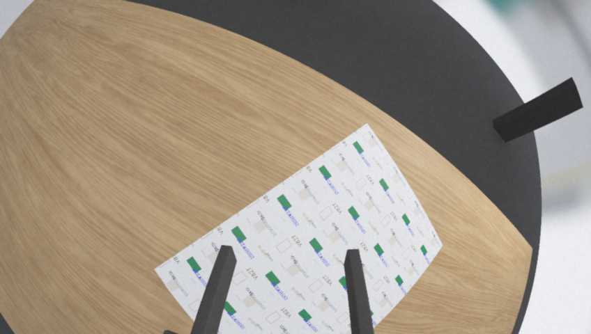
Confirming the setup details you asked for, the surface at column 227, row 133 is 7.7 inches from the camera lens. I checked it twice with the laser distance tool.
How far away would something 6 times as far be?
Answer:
46.2 inches
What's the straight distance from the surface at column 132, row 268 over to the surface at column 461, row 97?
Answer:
Around 94.5 inches
